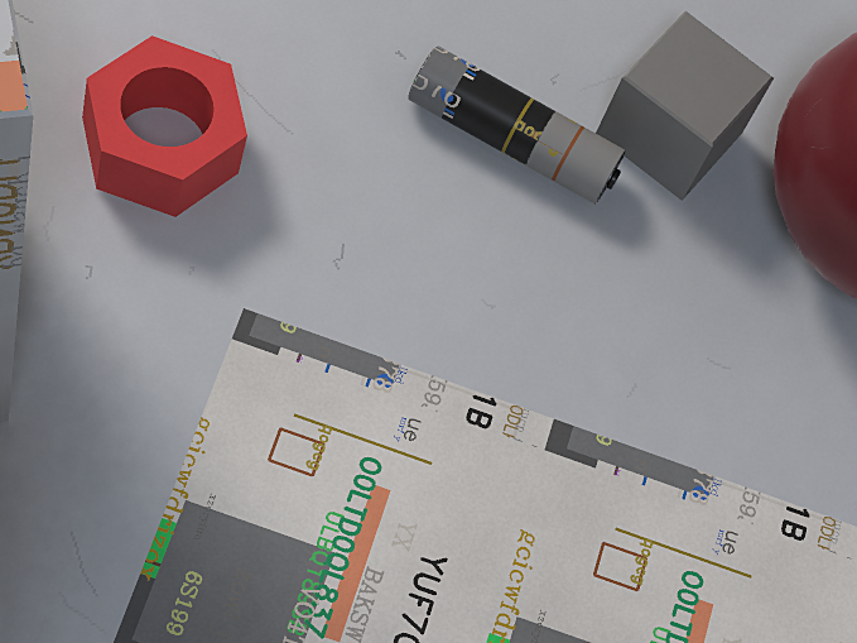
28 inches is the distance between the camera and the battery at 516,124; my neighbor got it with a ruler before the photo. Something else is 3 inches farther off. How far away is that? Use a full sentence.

Going by the figure you gave, it's 31 inches.

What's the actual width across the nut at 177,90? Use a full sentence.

Edge to edge, the nut at 177,90 spans 1.8 inches.

